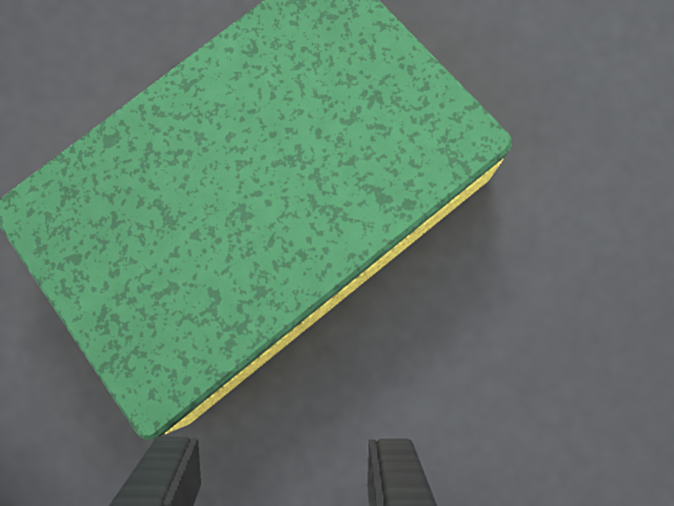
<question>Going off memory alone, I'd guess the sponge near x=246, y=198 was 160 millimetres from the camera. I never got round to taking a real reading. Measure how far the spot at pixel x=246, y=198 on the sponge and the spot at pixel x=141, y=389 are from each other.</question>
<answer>around 51 millimetres</answer>
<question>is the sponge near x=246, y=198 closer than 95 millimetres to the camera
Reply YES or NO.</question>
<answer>NO</answer>
